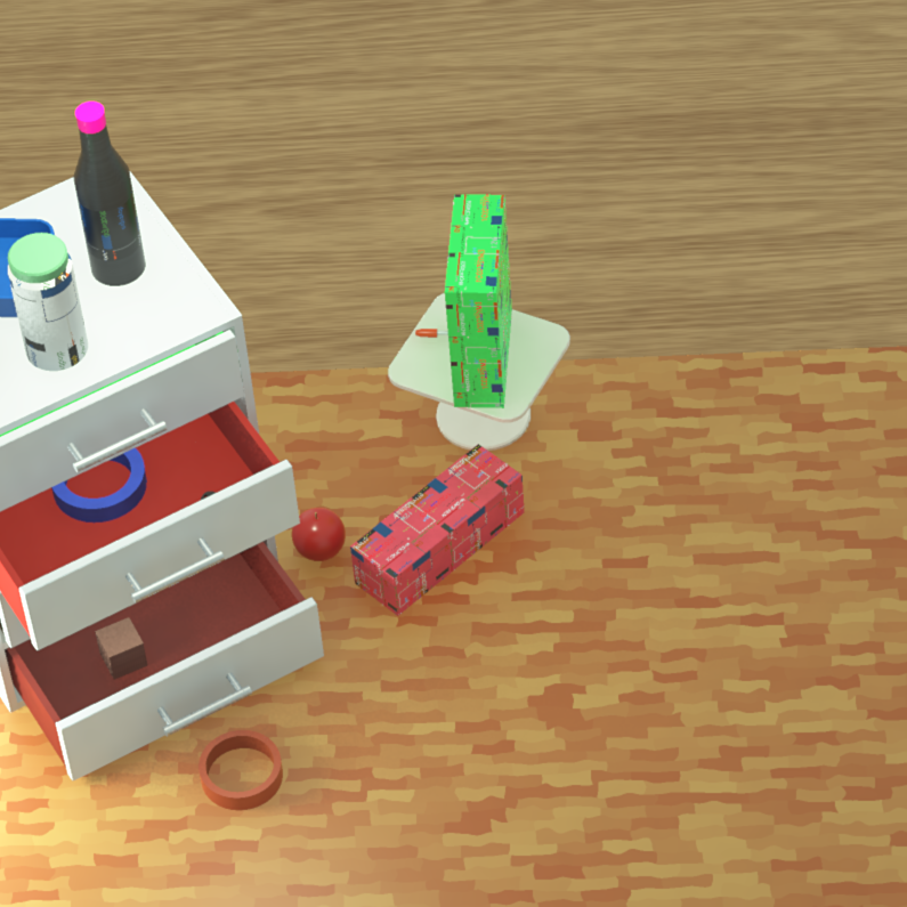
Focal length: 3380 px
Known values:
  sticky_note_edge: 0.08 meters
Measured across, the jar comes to 0.06 meters.
